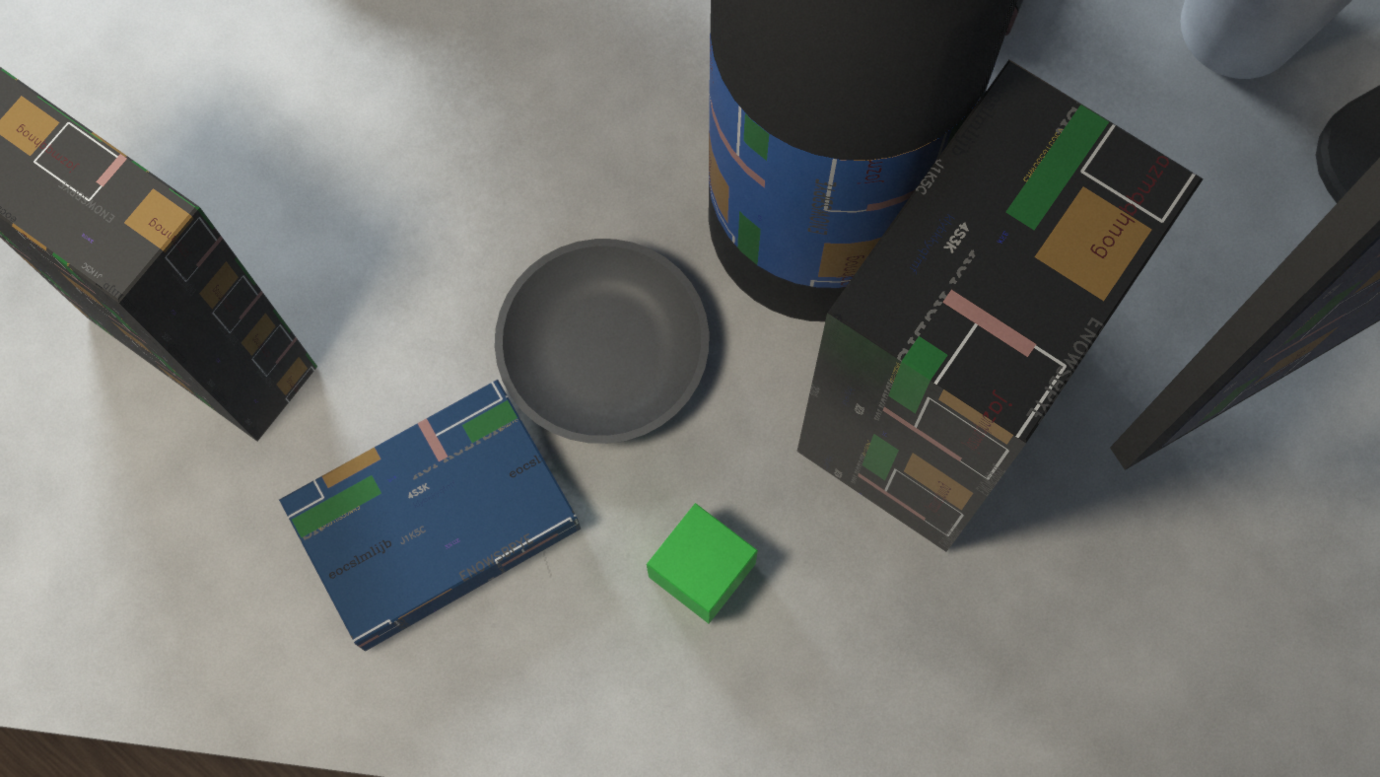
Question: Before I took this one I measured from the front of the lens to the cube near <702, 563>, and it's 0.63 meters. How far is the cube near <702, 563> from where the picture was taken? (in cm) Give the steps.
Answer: Depth = 63.0 cm (from the question)
Answer: 63.0 cm
